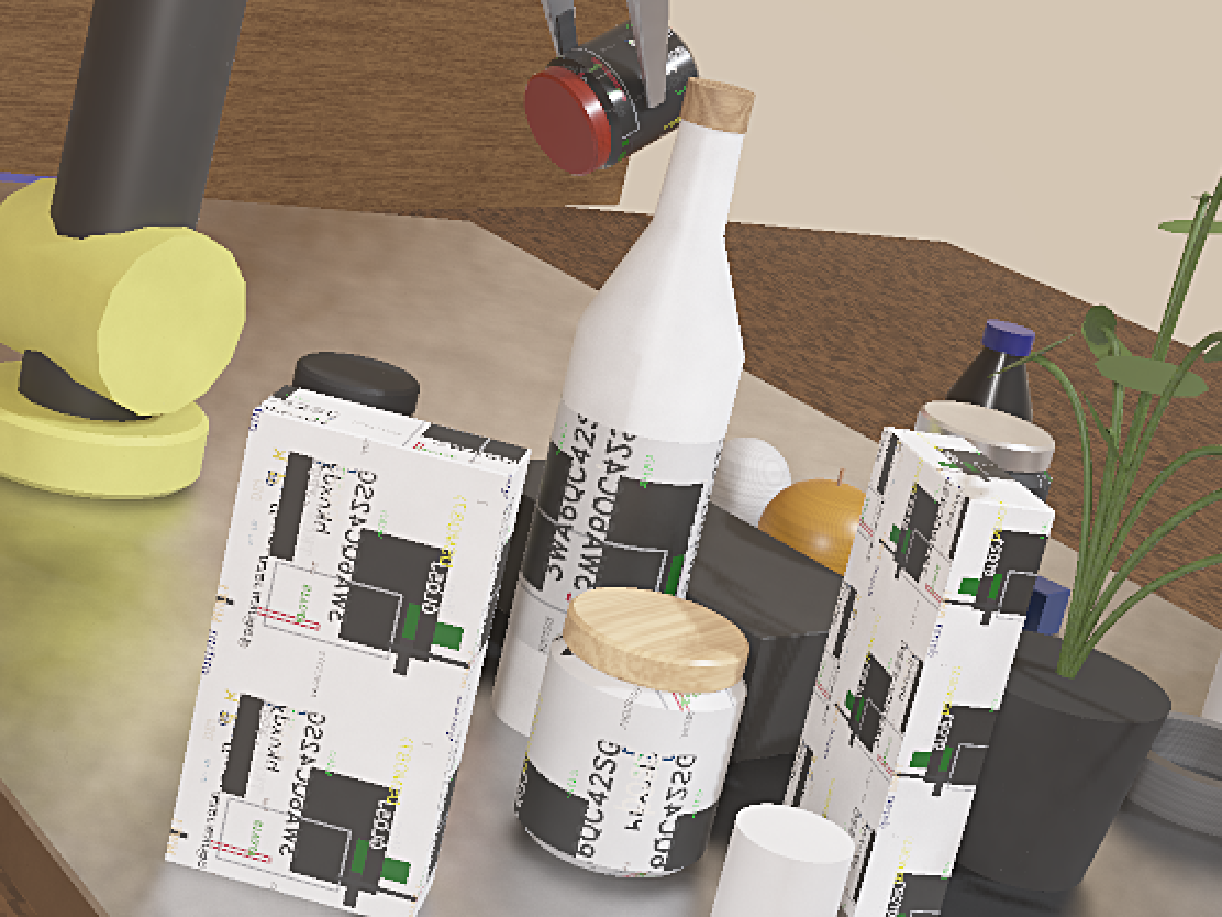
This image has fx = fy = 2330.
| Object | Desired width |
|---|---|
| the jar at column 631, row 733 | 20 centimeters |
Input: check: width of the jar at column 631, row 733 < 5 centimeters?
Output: No
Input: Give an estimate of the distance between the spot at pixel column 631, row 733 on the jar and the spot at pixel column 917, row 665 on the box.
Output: 12 centimeters
